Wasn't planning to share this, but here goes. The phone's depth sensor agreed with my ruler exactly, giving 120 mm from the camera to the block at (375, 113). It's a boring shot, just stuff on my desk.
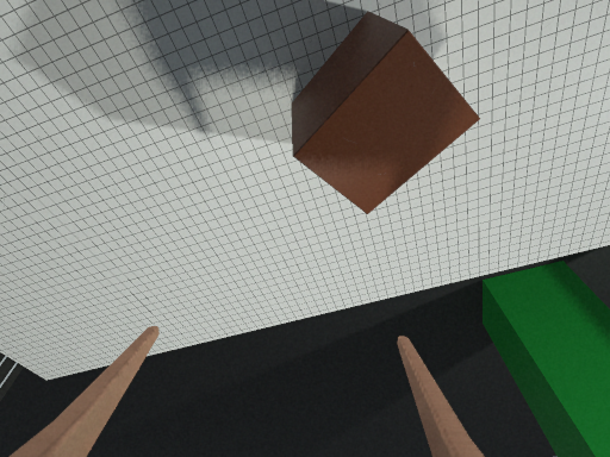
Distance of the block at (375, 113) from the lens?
I'll go with the given 120 mm.
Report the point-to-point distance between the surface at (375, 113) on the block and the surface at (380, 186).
Straight line: 31 mm.
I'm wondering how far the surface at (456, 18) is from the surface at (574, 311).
Straight line: 1503 mm.
